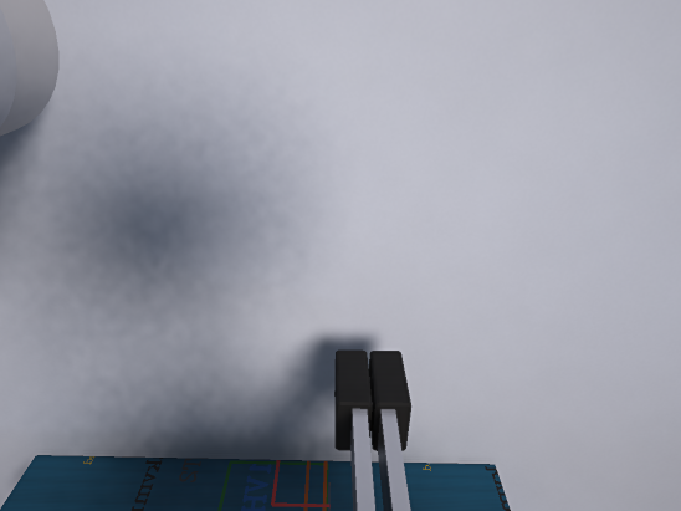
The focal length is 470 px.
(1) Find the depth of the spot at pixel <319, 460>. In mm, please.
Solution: Close to 159 millimetres.
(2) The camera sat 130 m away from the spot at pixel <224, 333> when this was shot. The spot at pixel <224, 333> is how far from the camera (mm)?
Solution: It looks closer to 133 millimetres, so I'd double-check that 130 m.
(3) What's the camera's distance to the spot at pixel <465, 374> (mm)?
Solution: 140 millimetres from the camera.
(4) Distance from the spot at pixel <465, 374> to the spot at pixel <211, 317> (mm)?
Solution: It comes to 76 millimetres.
